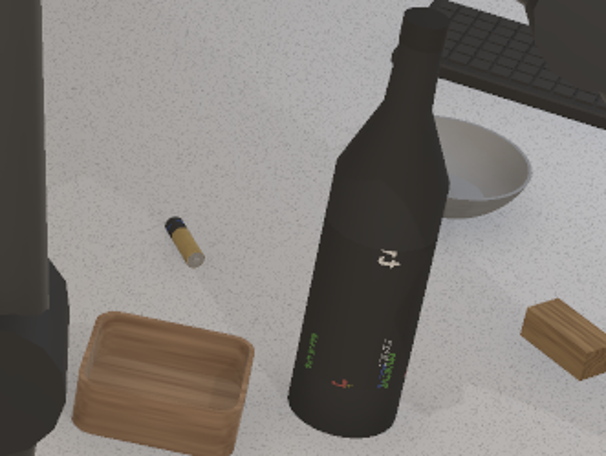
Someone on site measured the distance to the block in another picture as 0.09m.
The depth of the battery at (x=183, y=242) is 1.93m.
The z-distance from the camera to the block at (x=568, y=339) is 1.88m.
